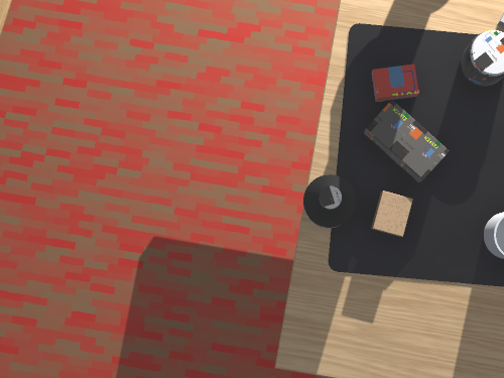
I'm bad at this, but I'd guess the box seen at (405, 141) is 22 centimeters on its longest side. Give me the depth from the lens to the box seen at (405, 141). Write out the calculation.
Actual size ≈ 12.1 cm
Opposite edges: (377, 115), (434, 166)
Size in the image = sqrt((434 - 377)^2 + (166 - 115)^2) = 76 px
Focal length ≈ 900 px
Depth = focal length * actual size / size in the image = 900 * 12.1 / 76 = 143.3 cm
